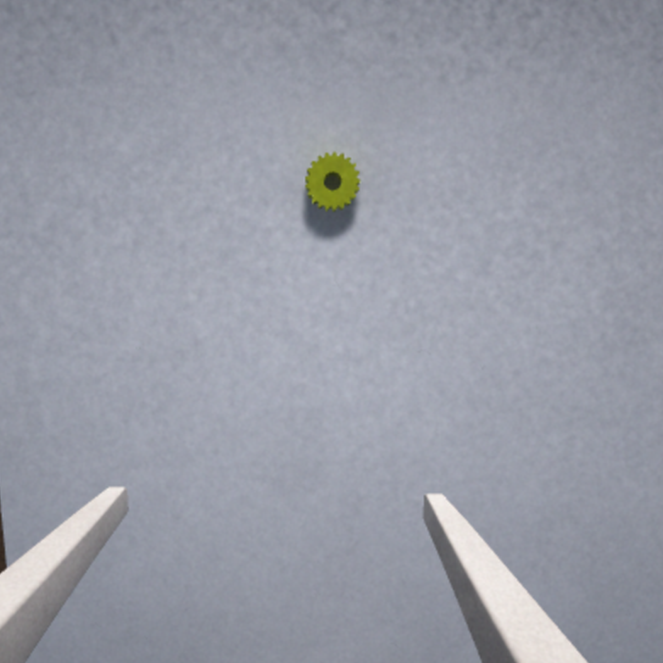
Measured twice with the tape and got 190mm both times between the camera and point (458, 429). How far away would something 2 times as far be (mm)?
380mm
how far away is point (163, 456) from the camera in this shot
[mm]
approximately 187mm
